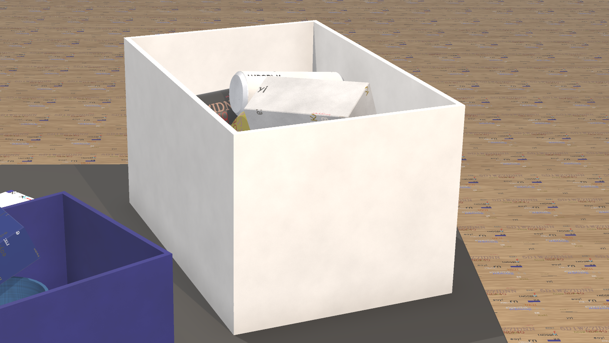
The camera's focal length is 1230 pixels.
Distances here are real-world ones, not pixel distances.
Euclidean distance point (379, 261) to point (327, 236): 7.5 cm
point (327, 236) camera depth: 128 cm
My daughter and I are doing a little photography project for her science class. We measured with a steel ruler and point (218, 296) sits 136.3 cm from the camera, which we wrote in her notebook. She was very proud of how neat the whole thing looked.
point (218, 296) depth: 136.3 cm
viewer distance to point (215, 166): 131.4 cm
